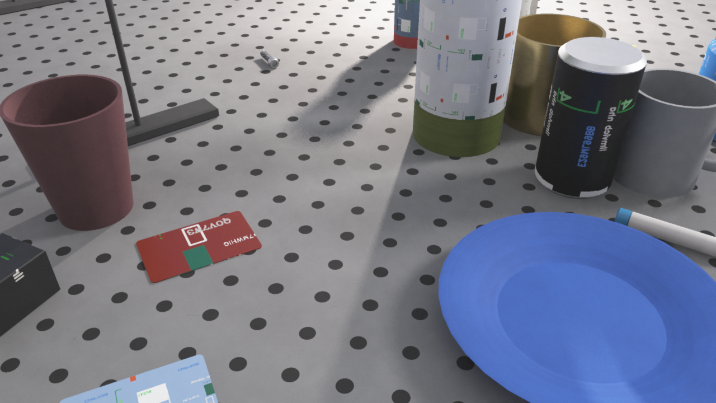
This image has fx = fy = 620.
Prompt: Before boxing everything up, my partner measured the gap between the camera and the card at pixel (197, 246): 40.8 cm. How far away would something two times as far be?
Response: 81.6 cm

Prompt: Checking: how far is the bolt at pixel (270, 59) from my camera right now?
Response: 63.3 cm

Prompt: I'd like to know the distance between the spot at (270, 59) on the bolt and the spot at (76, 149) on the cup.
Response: 29.1 cm

